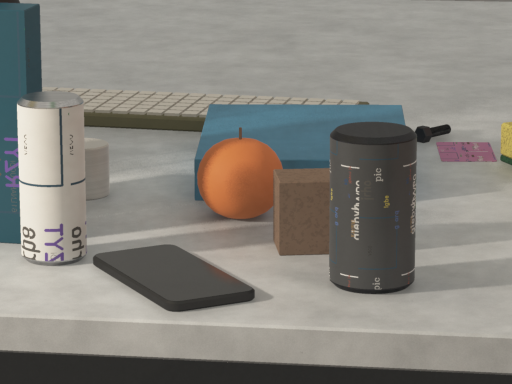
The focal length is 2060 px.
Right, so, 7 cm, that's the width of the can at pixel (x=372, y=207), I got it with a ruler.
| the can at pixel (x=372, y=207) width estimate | 7 cm. |
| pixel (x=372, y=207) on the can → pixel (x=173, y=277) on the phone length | 18 cm. |
